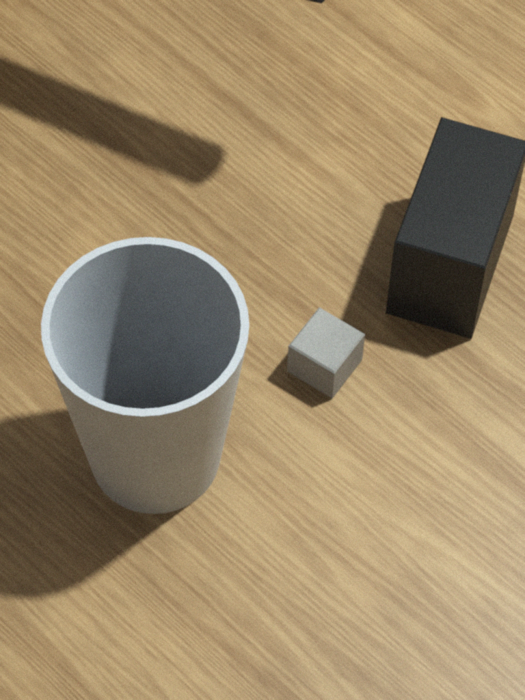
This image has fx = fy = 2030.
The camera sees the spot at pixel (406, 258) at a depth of 0.812 m.
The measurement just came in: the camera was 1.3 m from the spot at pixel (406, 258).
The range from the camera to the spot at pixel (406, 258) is 1.3 m.
